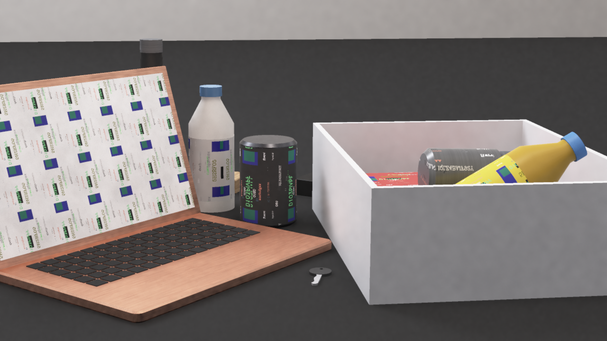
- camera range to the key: 1.121 m
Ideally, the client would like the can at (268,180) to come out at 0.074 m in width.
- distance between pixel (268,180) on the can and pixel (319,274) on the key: 0.214 m
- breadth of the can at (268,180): 0.072 m
